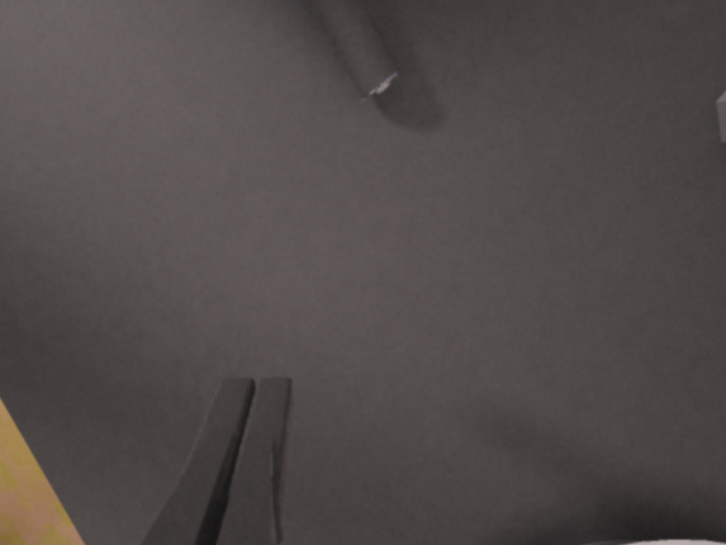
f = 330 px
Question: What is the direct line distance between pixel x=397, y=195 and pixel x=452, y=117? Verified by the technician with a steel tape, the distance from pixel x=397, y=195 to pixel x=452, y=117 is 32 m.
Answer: 32 m can't be right. It looks like about 32 mm.

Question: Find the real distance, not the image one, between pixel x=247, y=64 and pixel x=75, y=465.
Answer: About 222 mm.

